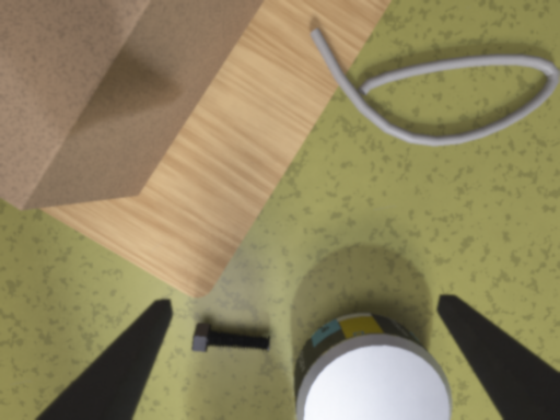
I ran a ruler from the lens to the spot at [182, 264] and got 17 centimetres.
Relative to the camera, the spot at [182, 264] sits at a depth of 17 centimetres.
